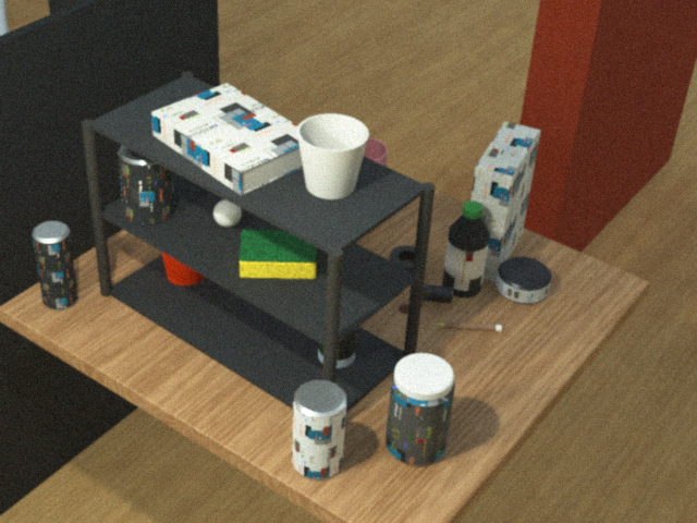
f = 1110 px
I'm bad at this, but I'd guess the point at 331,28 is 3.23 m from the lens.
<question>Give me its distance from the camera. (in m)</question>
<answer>About 3.96m.</answer>
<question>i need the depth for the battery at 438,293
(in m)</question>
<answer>About 1.73m.</answer>
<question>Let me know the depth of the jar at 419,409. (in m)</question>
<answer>About 1.4m.</answer>
